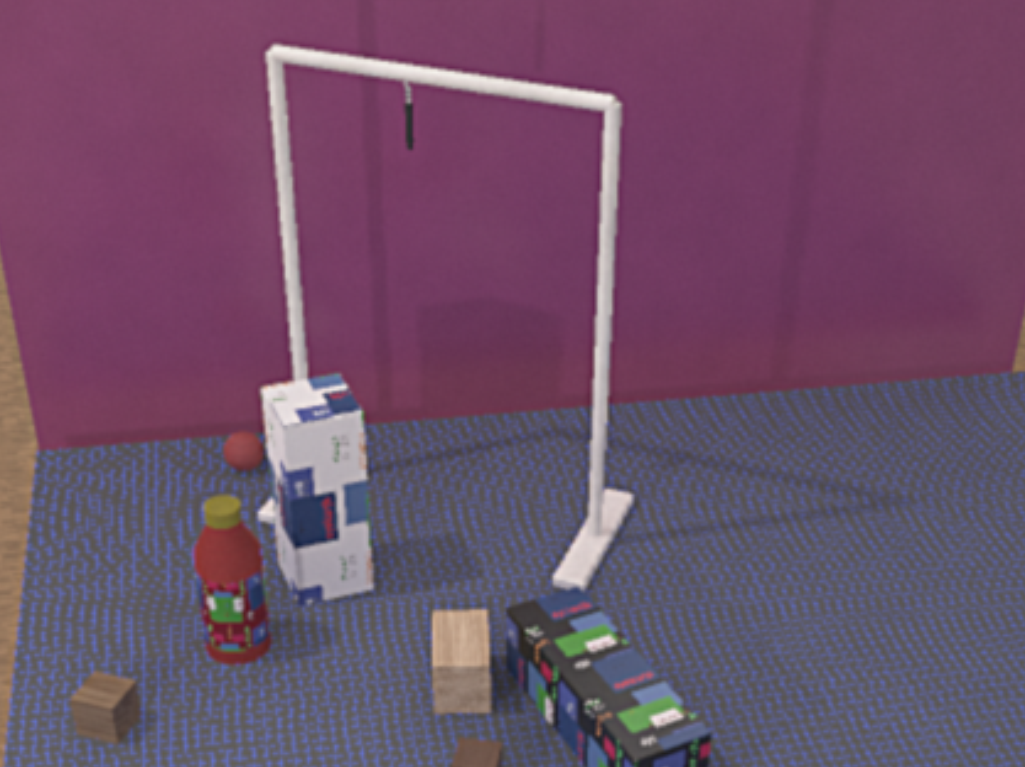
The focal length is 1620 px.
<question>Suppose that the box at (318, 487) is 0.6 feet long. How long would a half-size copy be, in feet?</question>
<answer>0.3 feet</answer>
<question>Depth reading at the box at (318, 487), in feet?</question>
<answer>4.2 feet</answer>
